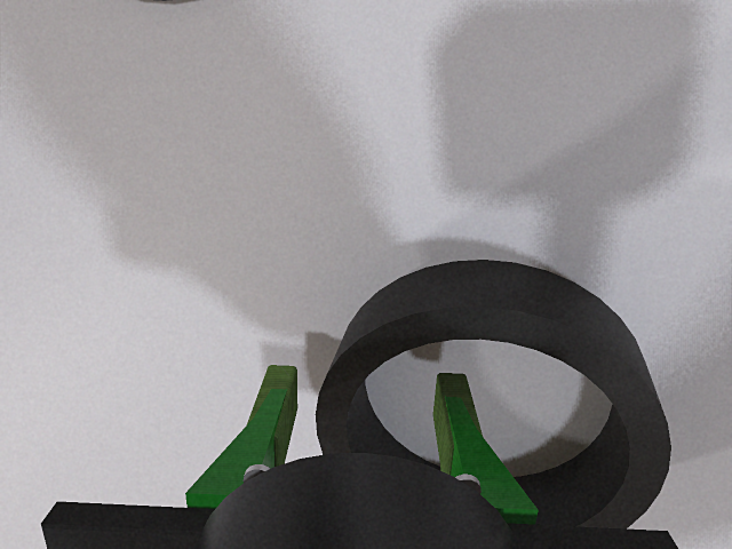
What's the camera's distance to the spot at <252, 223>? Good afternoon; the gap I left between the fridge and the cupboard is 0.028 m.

The spot at <252, 223> has a depth from the camera of 0.155 m.

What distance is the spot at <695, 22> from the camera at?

The spot at <695, 22> is at a depth of 0.108 m.

